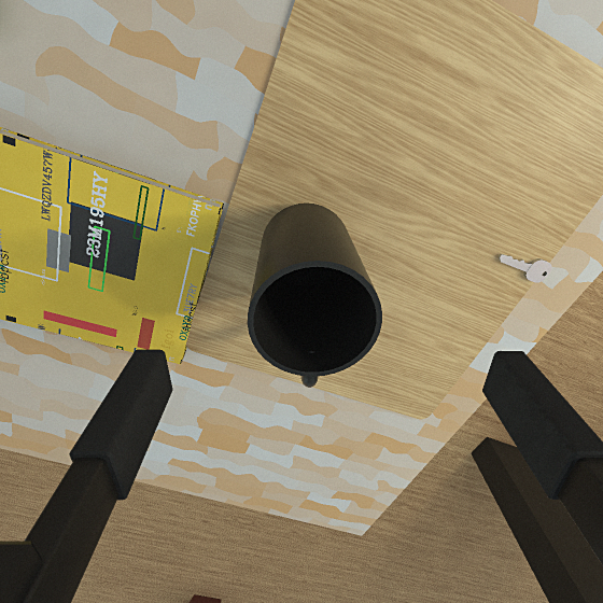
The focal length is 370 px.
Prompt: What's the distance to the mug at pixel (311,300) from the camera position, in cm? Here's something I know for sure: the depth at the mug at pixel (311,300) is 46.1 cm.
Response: 46.1 cm

